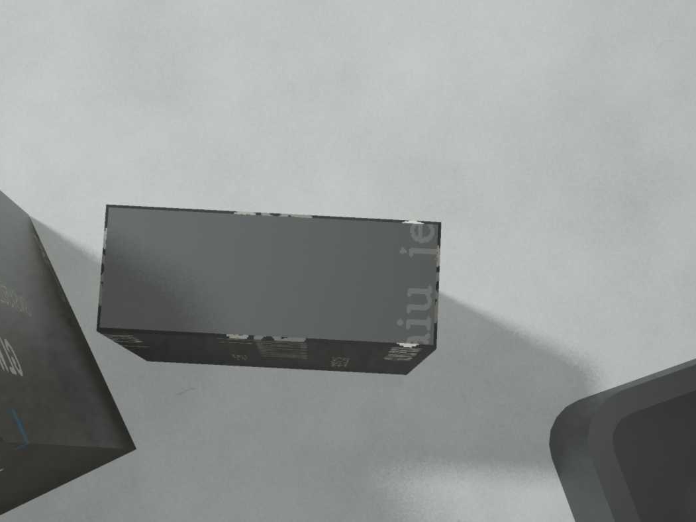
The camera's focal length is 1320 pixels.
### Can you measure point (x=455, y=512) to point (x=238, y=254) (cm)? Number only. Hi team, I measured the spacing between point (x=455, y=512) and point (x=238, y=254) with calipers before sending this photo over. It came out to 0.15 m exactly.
15

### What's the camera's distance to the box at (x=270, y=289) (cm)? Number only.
35.1

